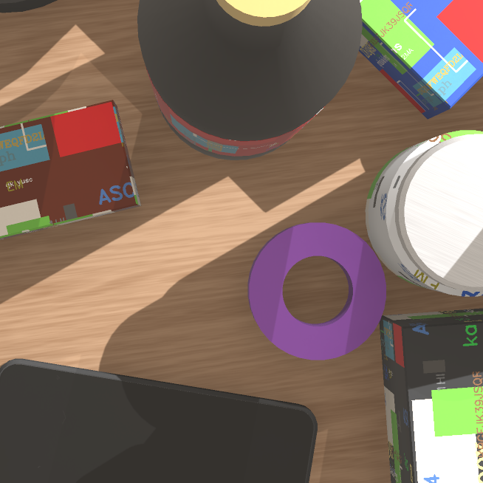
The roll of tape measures 6.2 cm across.
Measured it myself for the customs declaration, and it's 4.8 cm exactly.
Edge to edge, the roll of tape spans 4.8 cm.
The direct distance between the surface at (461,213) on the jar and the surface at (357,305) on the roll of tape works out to 7.3 cm.
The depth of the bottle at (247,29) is 31 cm.
